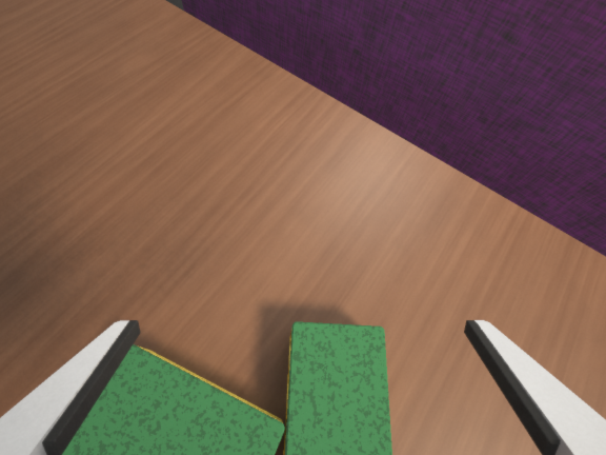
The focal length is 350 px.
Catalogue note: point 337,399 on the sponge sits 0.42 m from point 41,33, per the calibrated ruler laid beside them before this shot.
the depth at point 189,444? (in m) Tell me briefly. 0.17 m from the camera.
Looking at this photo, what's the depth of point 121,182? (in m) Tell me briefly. 0.27 m.
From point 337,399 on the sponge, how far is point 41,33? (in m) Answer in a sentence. The stated value is 0.42 m.
